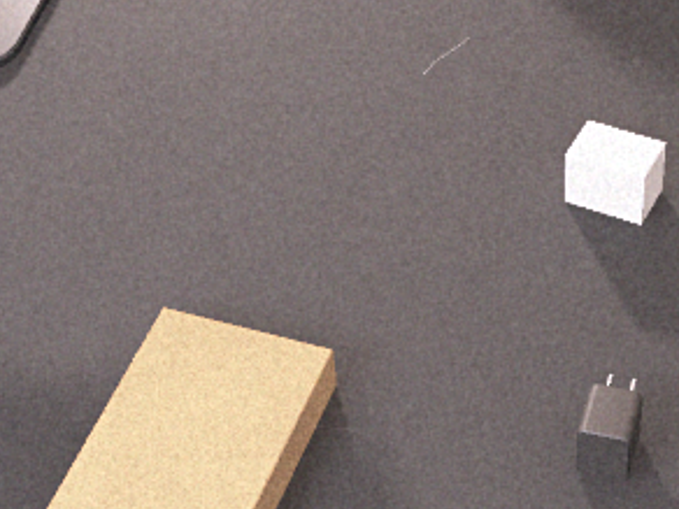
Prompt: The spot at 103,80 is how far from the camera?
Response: Approximately 50.9 in.

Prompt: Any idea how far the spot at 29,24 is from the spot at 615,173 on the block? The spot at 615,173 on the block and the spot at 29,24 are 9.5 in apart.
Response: It comes to 9.5 in.

